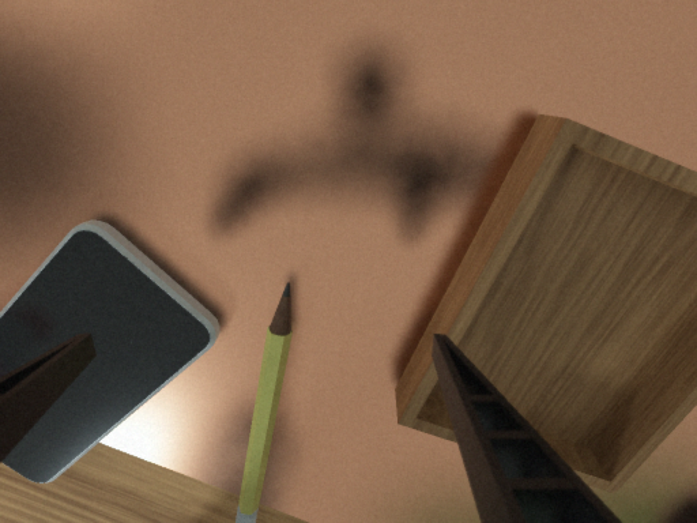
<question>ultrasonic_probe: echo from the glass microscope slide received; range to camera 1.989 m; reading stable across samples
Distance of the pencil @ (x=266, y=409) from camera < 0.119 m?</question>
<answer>no</answer>
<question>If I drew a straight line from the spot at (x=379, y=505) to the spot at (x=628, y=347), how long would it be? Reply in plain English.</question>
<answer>Between the spot at (x=379, y=505) and the spot at (x=628, y=347), the distance is 0.144 m.</answer>
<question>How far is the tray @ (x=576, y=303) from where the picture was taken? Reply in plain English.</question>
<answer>The tray @ (x=576, y=303) has a depth from the camera of 0.16 m.</answer>
